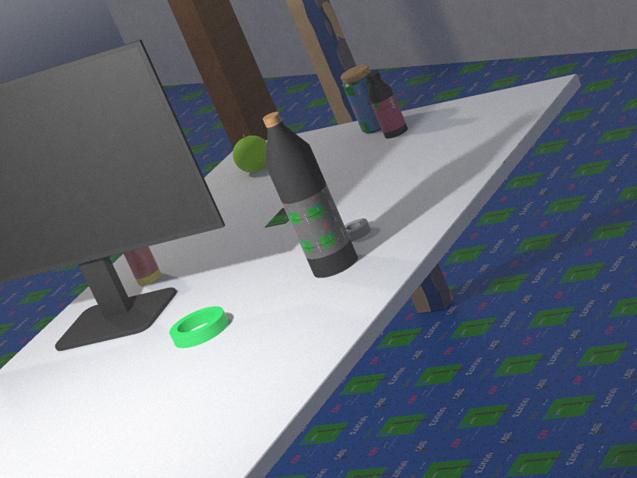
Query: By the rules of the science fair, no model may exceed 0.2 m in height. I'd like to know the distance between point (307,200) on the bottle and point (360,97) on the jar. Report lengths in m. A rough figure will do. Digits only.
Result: 0.7
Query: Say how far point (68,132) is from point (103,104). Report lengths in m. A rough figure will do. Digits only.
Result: 0.1
